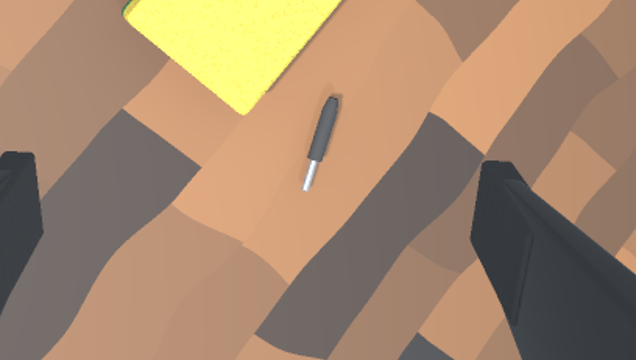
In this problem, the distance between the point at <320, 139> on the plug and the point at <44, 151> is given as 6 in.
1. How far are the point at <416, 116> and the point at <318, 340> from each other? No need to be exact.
6 in.
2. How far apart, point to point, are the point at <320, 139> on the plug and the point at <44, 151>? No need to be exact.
6 in.
